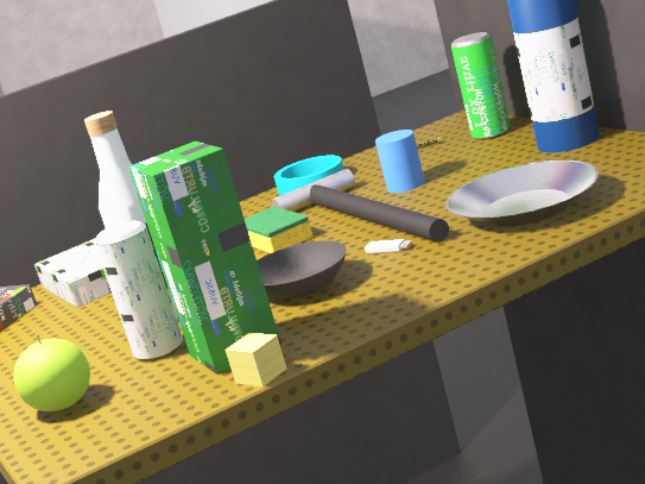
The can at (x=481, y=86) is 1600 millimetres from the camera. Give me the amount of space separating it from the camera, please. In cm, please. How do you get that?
Distance from the camera: about 160.0 cm (from the question)
No estimate is needed, so the answer is 160.0 cm.
